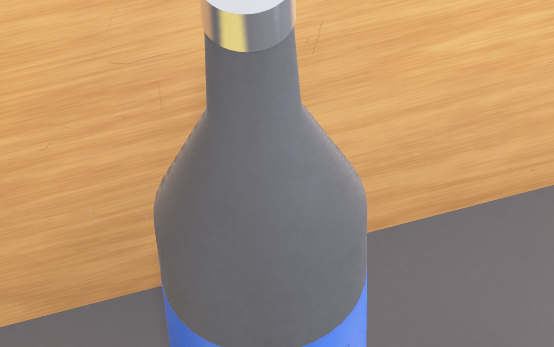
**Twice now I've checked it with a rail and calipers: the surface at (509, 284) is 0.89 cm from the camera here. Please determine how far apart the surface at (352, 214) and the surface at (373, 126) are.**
0.183m

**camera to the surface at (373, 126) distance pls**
0.854m

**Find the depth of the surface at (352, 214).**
0.675m

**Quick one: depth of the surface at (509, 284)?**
It looks closer to 0.892m, so I'd double-check that 0.89 cm.

